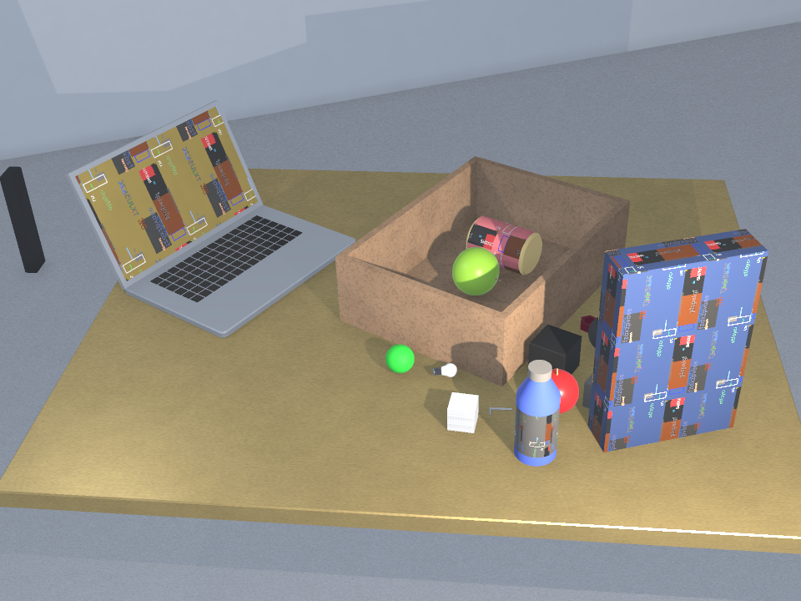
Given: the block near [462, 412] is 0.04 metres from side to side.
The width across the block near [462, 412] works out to 0.04 metres.
